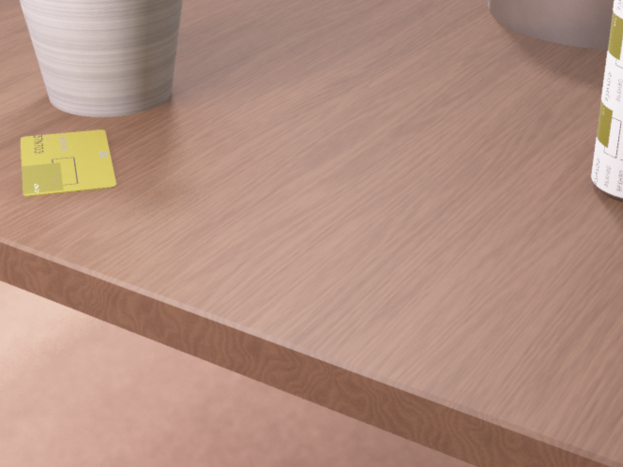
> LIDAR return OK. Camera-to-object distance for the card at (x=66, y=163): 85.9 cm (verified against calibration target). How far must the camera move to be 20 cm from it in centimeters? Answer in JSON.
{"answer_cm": 65.9}
